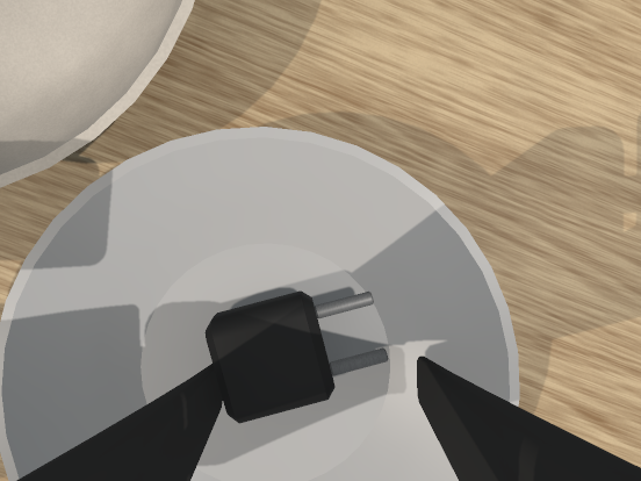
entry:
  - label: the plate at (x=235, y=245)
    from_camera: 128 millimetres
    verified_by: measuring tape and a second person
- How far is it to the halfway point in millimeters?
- Going by the figure you gave, it's 64 millimetres.
